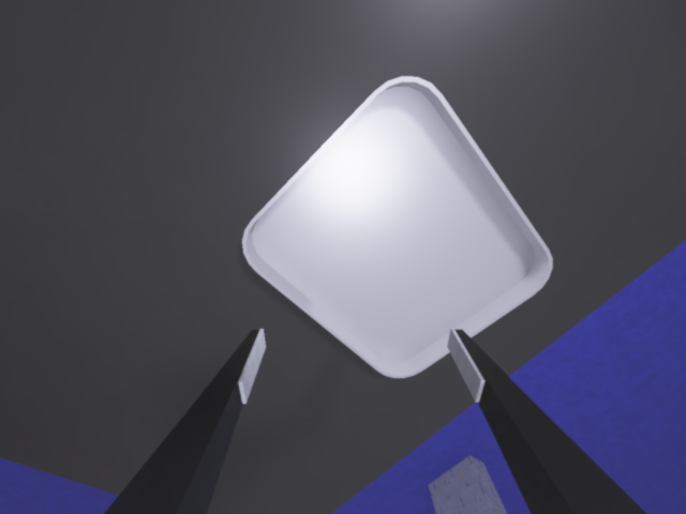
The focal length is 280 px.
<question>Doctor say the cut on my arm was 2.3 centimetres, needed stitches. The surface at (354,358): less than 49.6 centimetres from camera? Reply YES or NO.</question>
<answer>YES</answer>
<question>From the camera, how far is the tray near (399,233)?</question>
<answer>About 27.8 centimetres from the camera.</answer>
